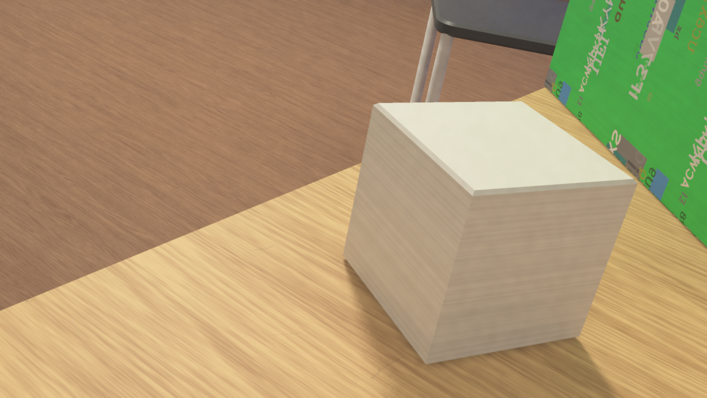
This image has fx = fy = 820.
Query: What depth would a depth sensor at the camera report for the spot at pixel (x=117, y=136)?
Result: roughly 201.2 cm
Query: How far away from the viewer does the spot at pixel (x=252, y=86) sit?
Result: roughly 246.1 cm
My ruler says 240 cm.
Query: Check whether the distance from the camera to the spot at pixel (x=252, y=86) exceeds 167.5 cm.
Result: yes
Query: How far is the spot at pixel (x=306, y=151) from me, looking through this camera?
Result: roughly 207.5 cm
